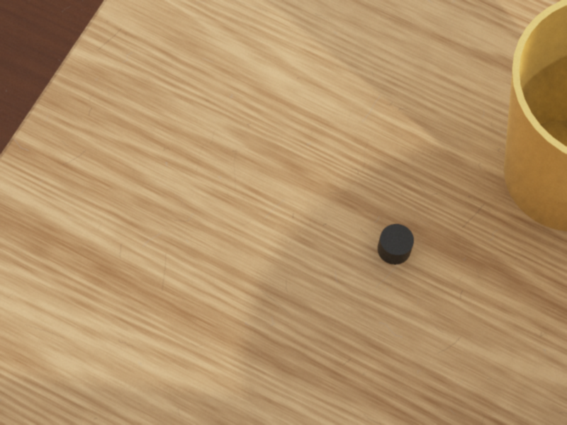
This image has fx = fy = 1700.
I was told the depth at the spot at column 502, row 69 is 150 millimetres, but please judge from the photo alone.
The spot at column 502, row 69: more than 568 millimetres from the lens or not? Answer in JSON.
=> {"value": true}
